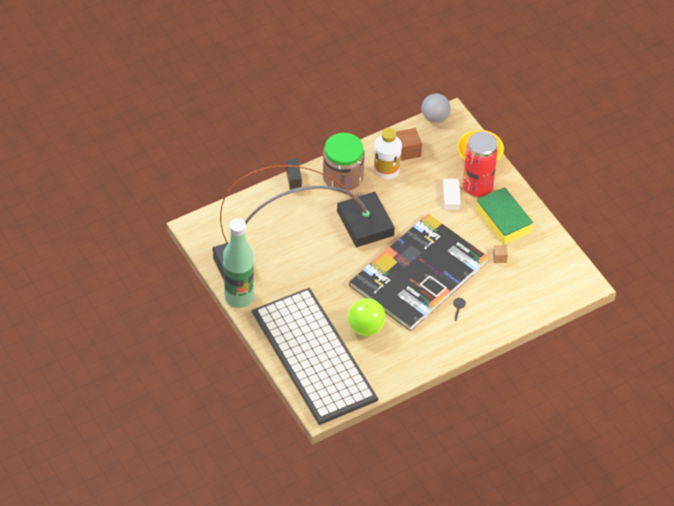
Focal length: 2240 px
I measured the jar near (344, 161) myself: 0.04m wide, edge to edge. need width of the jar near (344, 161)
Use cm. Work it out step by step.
Physical size = 4.0 cm (given)
There's nothing to calculate: the width is 4.0 cm.
